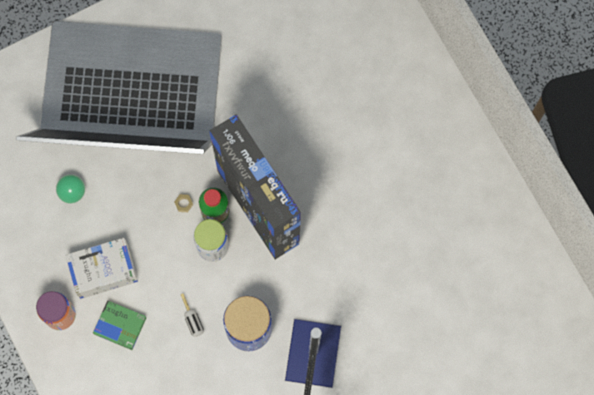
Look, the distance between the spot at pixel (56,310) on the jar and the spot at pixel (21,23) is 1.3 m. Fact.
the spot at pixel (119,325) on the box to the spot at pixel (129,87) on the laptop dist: 0.49 m
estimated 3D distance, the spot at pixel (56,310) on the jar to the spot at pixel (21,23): 1.3 m
